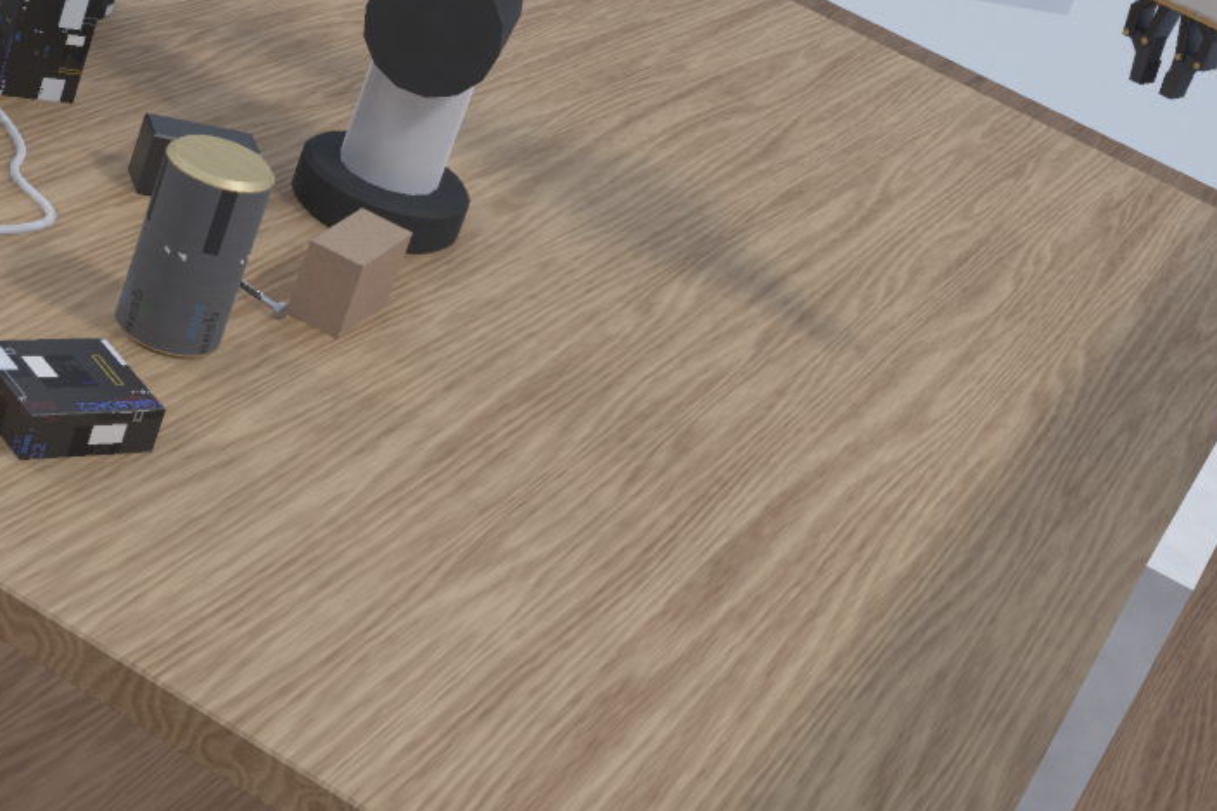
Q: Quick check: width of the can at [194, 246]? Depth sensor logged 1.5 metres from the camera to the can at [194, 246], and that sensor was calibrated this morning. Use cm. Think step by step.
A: Depth ~ 150.0 cm, as given
Endpoints: (142, 230), (246, 264)
Span in pixels = sqrt((246 - 142)**2 + (264 - 230)**2) = 109 px
Focal length ~ 2500 px
Physical span = depth * span in pixels / focal length = 150.0 * 109 / 2500 = 6.5 cm
